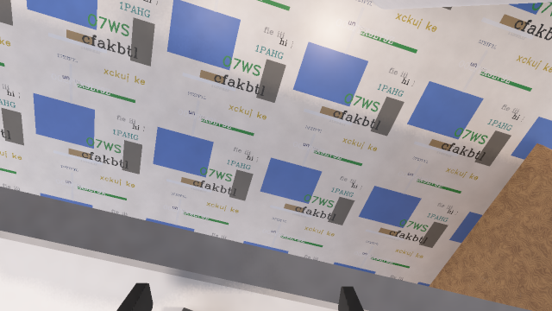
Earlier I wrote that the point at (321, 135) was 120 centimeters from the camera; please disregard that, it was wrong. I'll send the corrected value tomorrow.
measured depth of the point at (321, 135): 80.6 centimeters
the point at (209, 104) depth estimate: 77.2 centimeters
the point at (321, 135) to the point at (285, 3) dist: 33.9 centimeters
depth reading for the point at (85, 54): 72 centimeters
